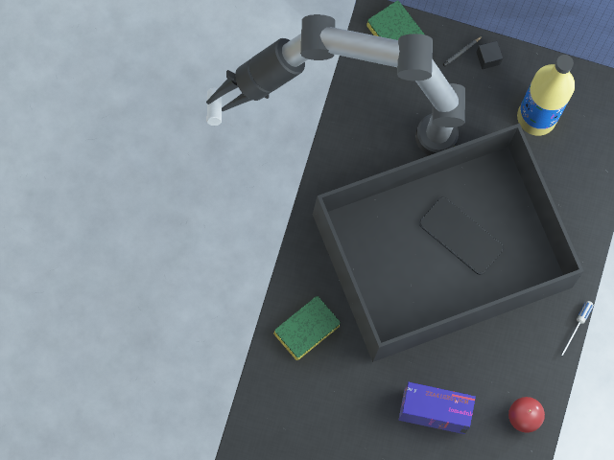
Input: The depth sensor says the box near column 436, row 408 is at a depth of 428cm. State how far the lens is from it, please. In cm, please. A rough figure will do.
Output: 428cm
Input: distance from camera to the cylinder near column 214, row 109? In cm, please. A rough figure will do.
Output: Approx. 435cm
